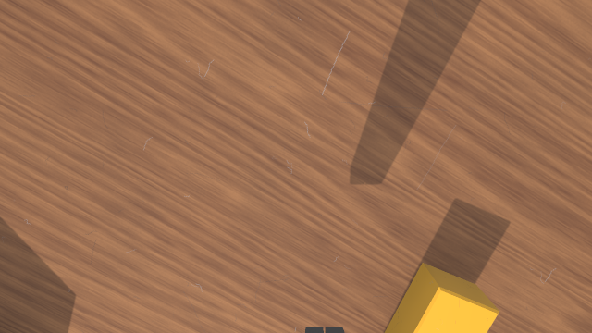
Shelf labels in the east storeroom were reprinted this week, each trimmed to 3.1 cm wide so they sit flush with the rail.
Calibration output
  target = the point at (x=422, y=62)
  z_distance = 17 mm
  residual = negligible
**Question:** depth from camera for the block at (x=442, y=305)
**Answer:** 16.7 cm

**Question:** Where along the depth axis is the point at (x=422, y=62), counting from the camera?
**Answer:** That 17 mm doesn't fit this picture. I'd estimate 17 cm.

